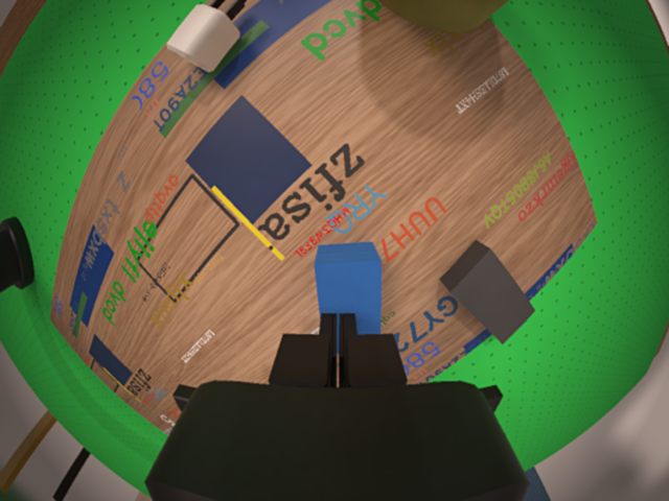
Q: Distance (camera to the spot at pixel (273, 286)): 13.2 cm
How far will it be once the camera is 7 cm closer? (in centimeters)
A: 6.2 cm
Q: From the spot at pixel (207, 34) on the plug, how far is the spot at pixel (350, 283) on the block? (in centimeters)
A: Around 12.1 cm
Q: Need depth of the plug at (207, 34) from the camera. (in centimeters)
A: Around 7.2 cm
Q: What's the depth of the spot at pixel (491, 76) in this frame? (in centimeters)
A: Around 9.6 cm
